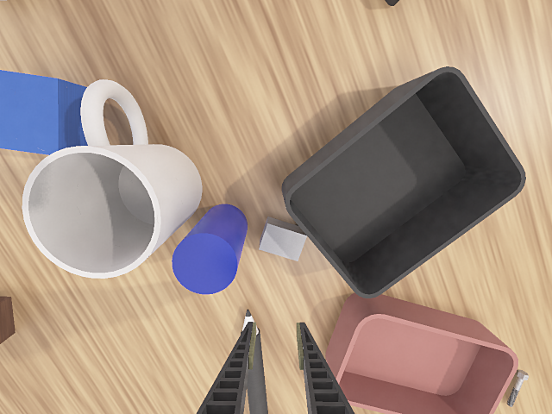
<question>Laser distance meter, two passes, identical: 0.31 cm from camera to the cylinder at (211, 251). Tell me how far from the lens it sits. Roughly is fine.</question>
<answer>It looks closer to 17 cm, so I'd double-check that 0.31 cm.</answer>
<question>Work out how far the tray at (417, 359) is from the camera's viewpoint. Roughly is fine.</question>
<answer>28 cm</answer>
